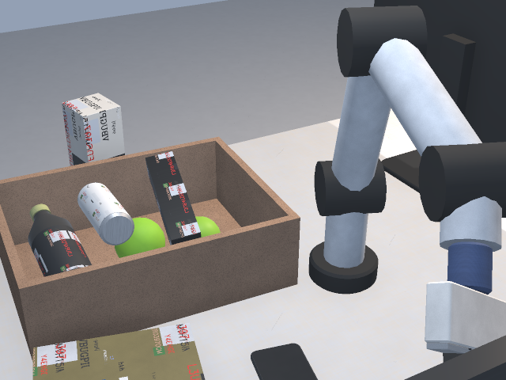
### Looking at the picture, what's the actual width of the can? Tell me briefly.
The width across the can works out to 50 mm.

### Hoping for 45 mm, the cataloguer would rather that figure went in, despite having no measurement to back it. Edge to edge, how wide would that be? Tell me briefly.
The width across the can works out to 50 mm.

